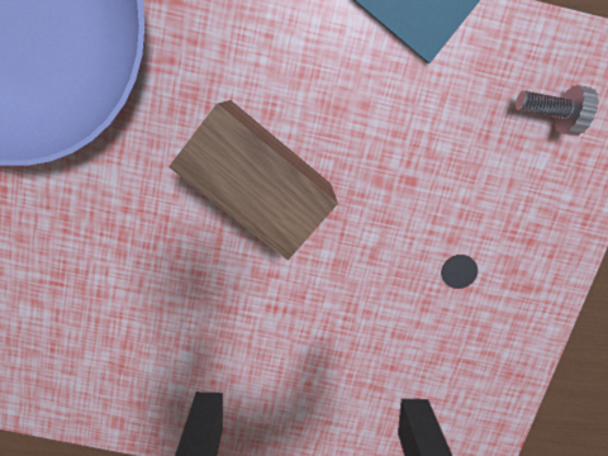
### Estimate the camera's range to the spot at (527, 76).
~30.7 cm

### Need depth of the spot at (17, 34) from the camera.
~29.1 cm

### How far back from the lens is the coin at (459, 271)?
~34 cm

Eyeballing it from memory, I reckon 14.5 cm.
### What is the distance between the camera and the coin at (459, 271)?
~34 cm

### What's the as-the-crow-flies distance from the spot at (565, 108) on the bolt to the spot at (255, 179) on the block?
~18.6 cm

